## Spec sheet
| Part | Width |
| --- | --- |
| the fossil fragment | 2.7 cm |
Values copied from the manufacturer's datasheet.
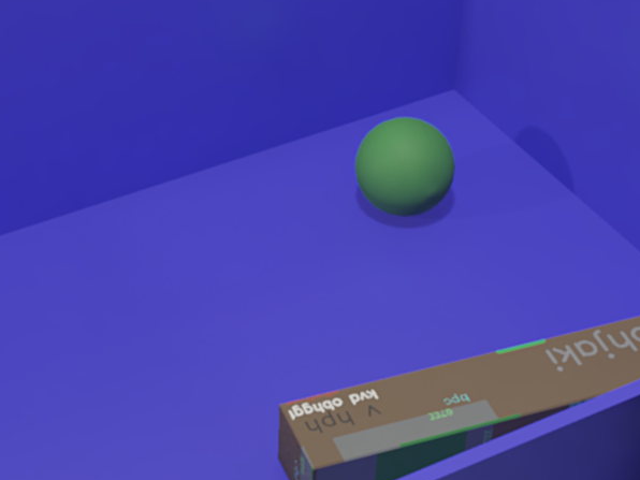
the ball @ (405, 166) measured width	5.5 cm.
